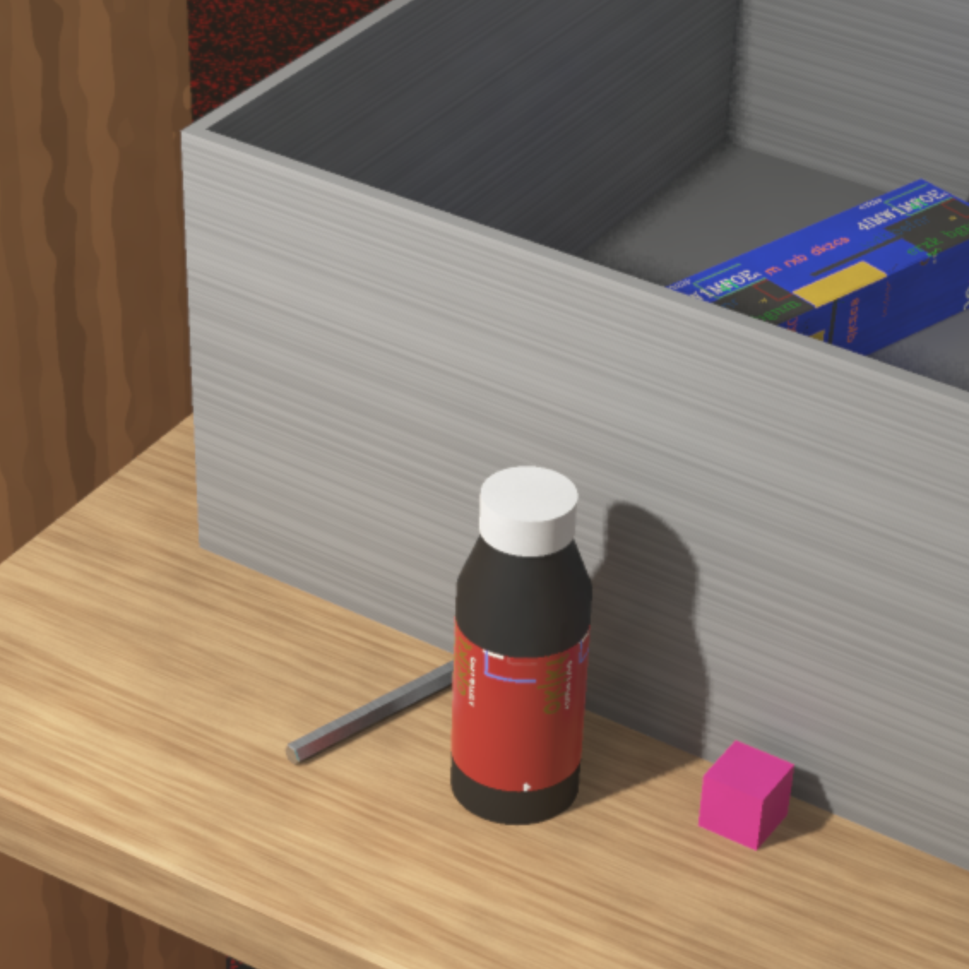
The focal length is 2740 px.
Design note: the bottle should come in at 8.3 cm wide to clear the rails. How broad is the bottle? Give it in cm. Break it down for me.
Distance from the camera ~ 86.9 cm
Endpoints: (454, 643), (587, 648)
Apparent span = sqrt((587 - 454)**2 + (648 - 643)**2) = 133 px
Physical span = distance from the camera * apparent span / focal length = 86.9 * 133 / 2740 = 4.2 cm
